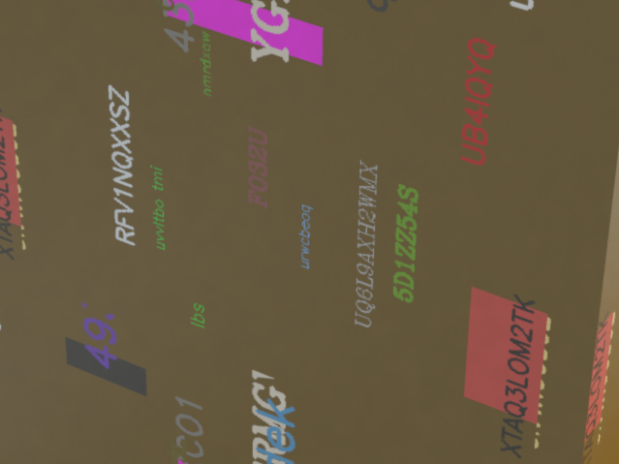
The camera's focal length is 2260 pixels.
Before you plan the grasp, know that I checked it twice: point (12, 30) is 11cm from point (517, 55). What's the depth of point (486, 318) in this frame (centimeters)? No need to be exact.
41
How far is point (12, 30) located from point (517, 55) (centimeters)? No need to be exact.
11
